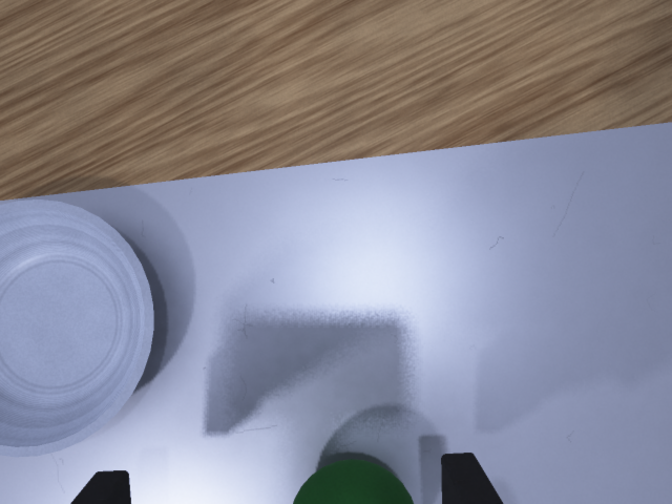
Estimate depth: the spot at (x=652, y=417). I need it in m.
approximately 0.18 meters
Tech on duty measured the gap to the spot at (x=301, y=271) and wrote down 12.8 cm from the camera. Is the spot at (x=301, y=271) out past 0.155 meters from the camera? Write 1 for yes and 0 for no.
0
